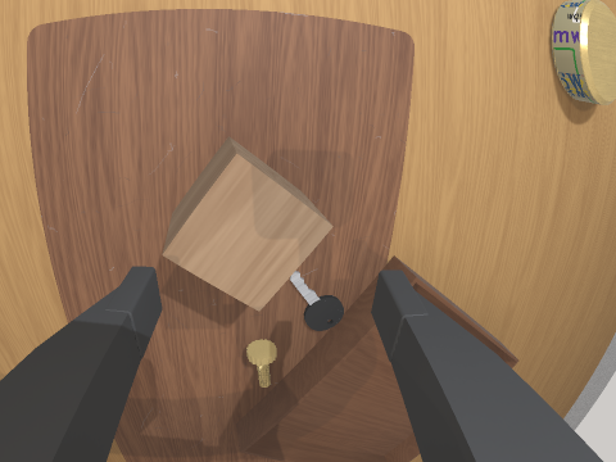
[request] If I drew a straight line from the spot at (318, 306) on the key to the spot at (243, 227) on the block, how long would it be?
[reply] roughly 4.1 inches
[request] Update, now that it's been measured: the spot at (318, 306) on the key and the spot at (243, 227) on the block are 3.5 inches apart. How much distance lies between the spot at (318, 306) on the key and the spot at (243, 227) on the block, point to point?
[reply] The stated value is 3.5 inches.
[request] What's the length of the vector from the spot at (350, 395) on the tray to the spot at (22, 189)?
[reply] 9.5 inches
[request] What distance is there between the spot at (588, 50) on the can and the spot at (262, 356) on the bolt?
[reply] 10.5 inches
